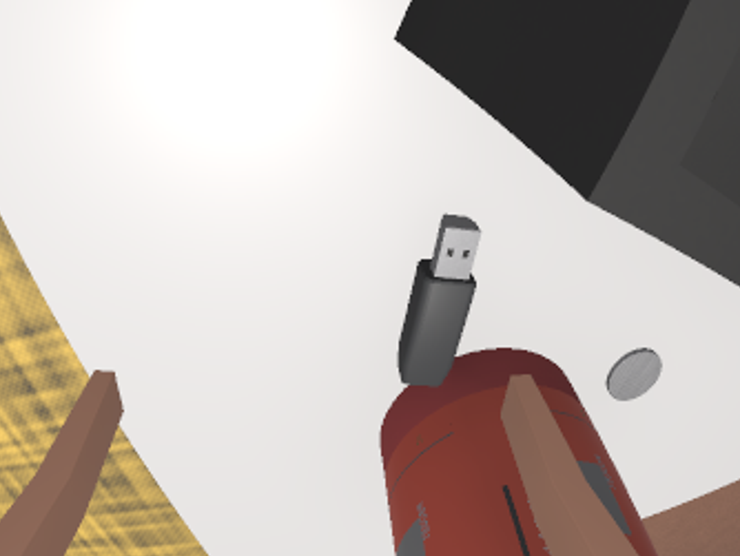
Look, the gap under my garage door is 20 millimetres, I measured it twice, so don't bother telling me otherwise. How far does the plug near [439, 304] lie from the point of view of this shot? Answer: The plug near [439, 304] sits about 128 millimetres away.
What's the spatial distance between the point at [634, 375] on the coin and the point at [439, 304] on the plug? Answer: Estimated: 73 millimetres.
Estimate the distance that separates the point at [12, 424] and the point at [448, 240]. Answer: About 135 millimetres apart.
